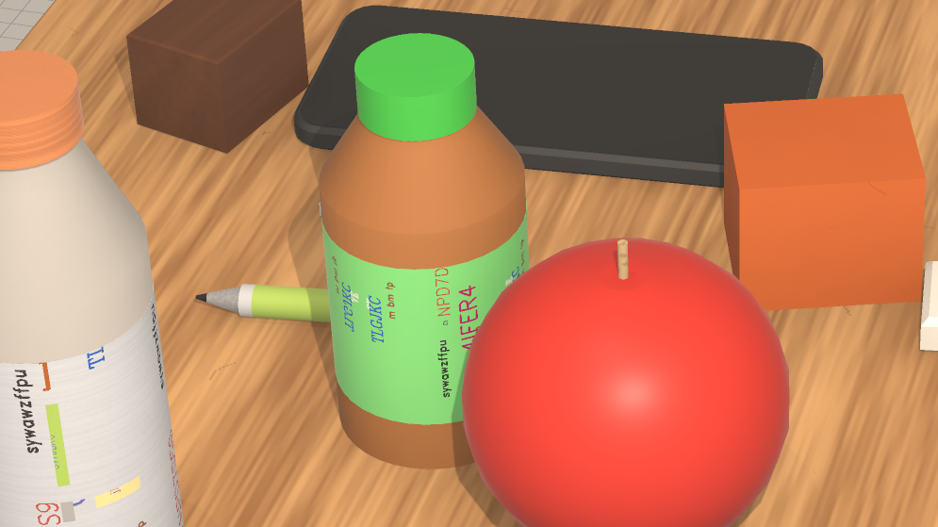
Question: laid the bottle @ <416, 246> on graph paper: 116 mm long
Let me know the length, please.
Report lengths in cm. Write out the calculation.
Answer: Real size ~ 11.6 cm (given)
So the length is 11.6 cm.
